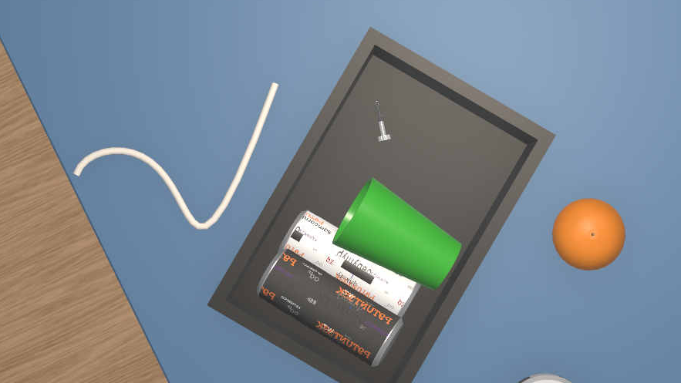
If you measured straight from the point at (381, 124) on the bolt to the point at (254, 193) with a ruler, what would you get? 0.5 ft
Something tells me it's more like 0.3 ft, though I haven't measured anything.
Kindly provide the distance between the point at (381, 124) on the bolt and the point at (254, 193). 0.5 ft
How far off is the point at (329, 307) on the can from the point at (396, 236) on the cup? 0.3 ft
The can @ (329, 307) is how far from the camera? 6.5 ft
